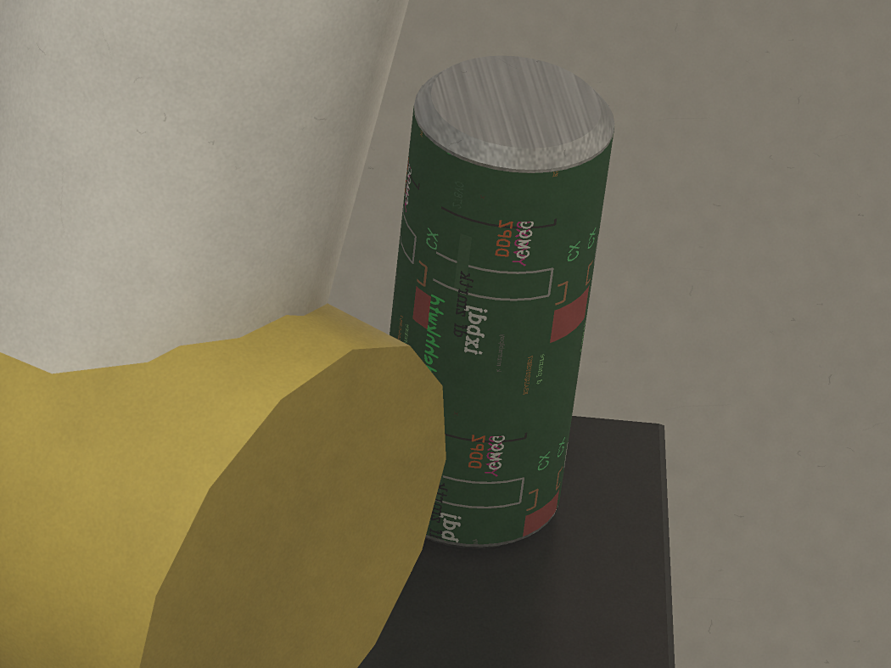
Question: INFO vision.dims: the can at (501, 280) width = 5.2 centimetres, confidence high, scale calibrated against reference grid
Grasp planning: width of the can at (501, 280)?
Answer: 5.2 centimetres

